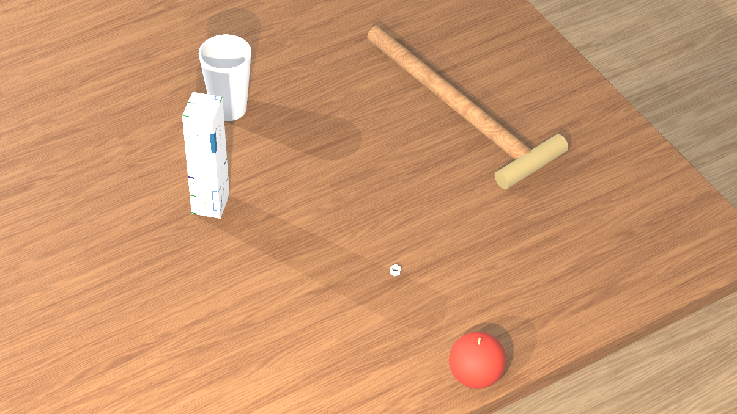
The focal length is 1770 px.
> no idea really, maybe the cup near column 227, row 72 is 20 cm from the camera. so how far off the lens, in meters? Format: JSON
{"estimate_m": 2.35}
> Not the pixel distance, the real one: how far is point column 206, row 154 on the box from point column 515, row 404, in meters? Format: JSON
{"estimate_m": 0.9}
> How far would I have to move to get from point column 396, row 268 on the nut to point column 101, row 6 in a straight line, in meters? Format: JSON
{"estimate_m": 0.66}
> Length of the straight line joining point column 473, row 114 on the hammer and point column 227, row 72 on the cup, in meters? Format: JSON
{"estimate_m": 0.34}
